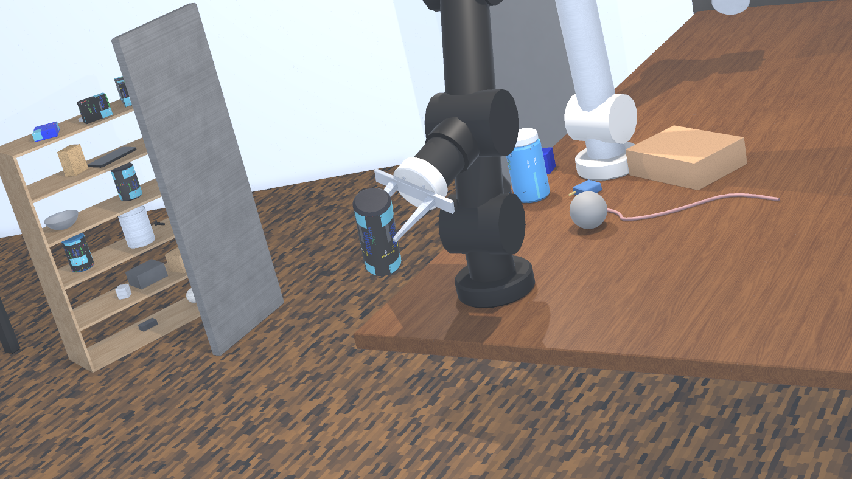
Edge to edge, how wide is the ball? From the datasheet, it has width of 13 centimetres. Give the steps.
True size = 13.0 cm (given)
There's nothing to calculate: the width is 13.0 cm.
